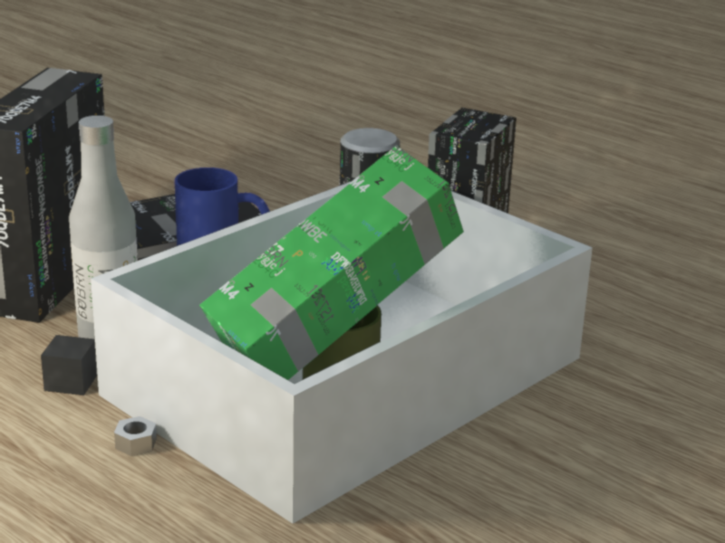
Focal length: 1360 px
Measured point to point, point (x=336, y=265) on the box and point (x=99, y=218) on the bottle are 249 mm apart.
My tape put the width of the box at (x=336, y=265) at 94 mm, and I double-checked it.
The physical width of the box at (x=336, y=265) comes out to 94 mm.
